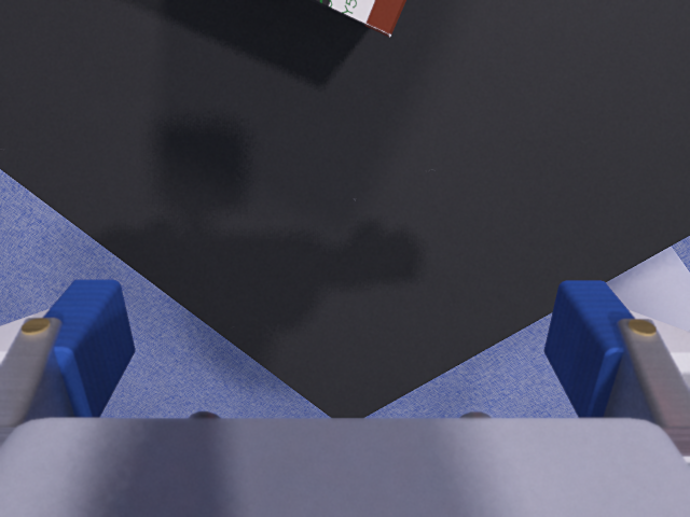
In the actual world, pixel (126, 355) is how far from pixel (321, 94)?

Around 168 mm.

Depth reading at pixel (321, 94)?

Around 249 mm.

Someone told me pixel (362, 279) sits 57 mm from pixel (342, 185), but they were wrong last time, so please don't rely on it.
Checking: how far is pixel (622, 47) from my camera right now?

Close to 223 mm.

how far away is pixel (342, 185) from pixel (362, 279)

About 59 mm apart.

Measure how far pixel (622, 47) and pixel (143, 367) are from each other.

Around 1429 mm.

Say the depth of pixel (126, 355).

It's roughly 116 mm from the lens.

